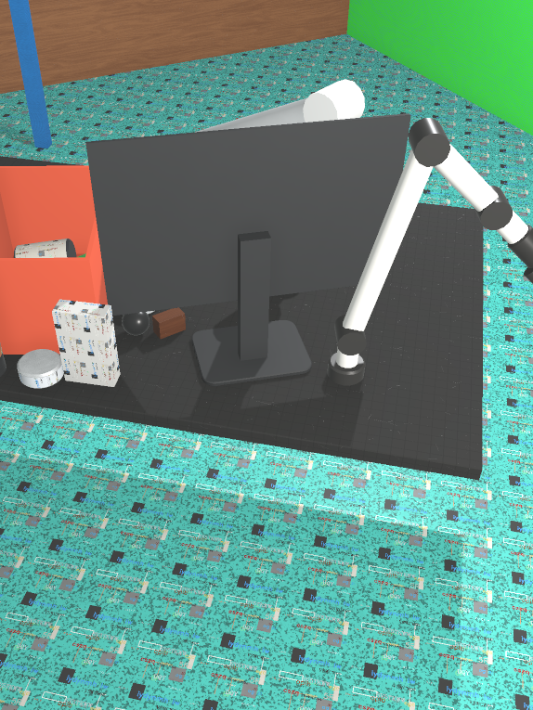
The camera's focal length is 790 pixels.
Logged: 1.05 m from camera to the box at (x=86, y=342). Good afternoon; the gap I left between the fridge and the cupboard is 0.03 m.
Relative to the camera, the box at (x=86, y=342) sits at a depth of 1.05 m.
